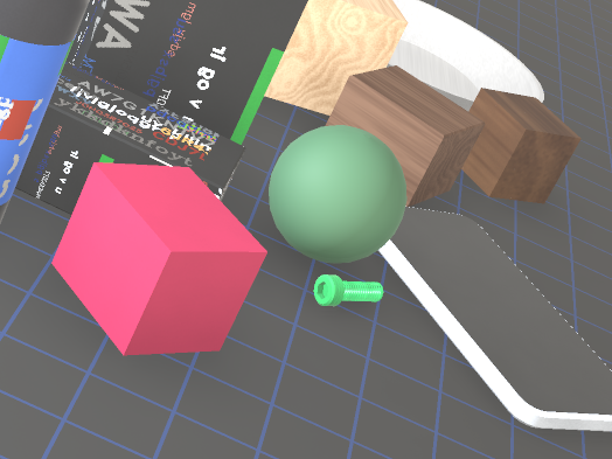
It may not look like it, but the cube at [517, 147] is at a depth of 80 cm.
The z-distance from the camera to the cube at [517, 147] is 80 cm.
